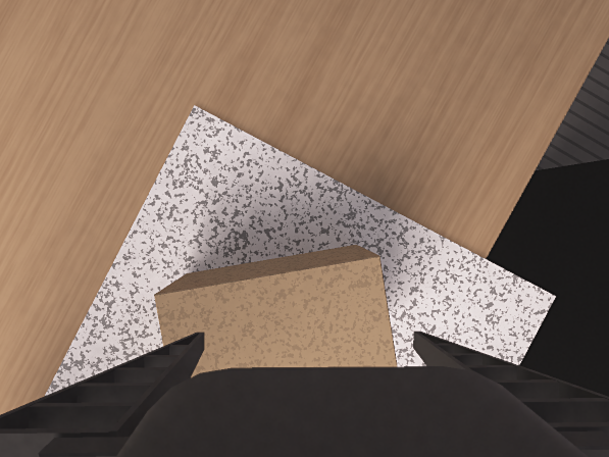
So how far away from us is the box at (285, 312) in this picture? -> ~28.9 centimetres
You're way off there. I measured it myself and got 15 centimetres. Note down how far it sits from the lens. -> 15 centimetres
